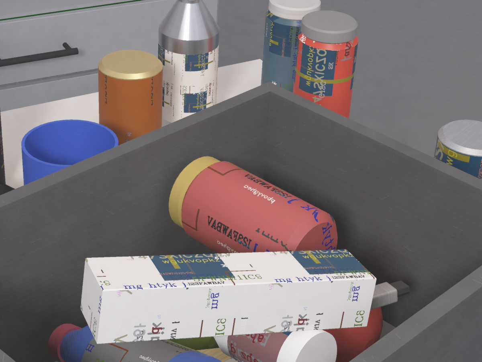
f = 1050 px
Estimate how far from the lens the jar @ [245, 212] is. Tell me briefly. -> The z-distance from the camera to the jar @ [245, 212] is 81.2 cm.
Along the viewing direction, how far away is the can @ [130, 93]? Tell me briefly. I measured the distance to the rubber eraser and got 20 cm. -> Relative to the camera, the can @ [130, 93] sits at a depth of 106 cm.
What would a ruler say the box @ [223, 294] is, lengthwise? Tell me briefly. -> The true length of the box @ [223, 294], not its pixel size, is 19.6 cm.
